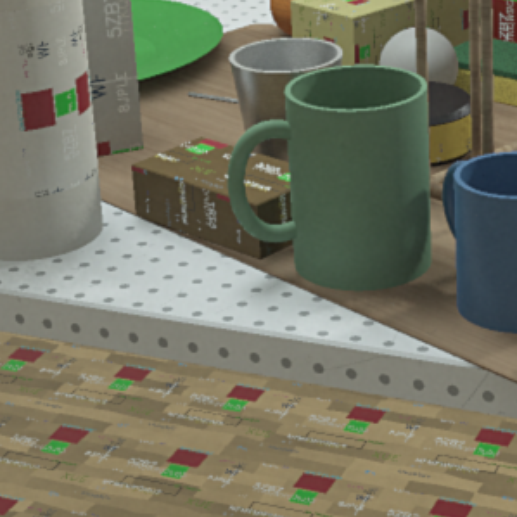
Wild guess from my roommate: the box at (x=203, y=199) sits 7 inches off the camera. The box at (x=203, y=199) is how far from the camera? The box at (x=203, y=199) sits about 39.7 inches away.
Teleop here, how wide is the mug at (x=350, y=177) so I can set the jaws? I'd say 4.4 inches.
